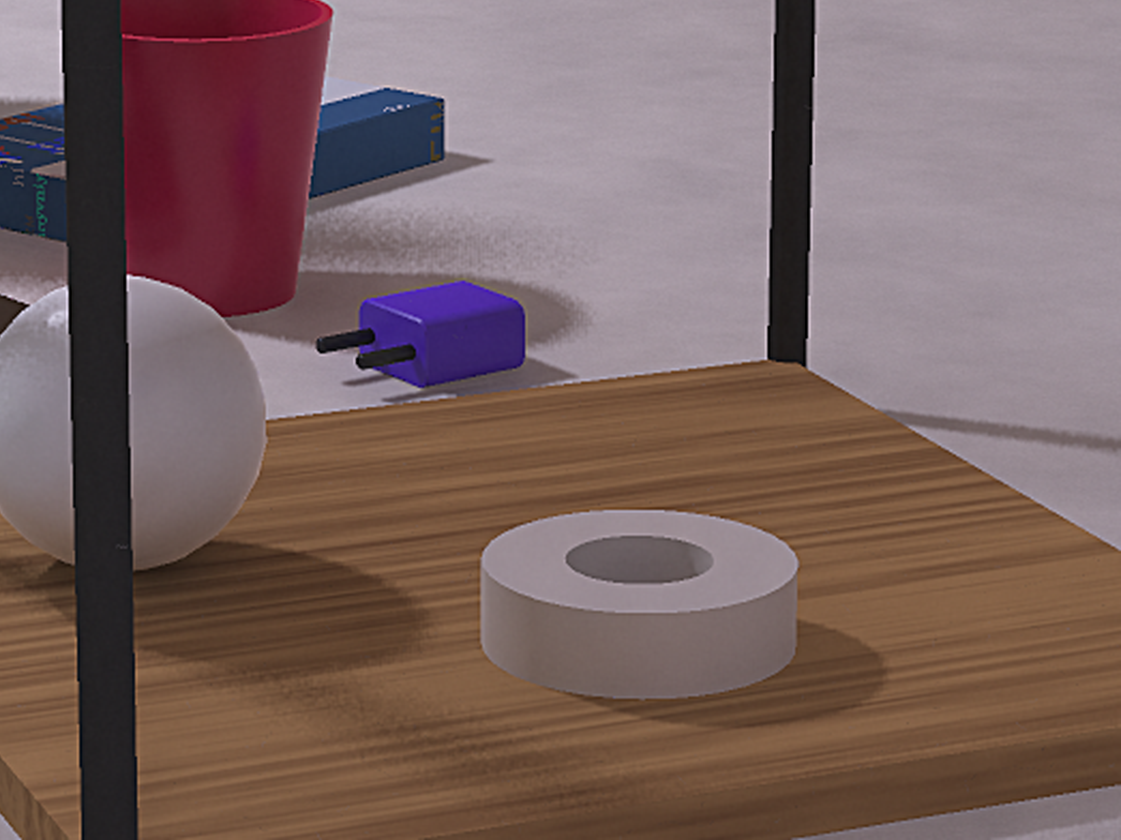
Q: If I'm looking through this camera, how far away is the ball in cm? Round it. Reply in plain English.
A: The ball sits about 94 centimetres away.
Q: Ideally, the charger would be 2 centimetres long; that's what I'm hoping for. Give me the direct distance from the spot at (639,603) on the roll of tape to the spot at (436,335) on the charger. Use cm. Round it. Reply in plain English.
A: Around 26 centimetres.
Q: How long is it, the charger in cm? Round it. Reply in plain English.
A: Around 5 centimetres long.
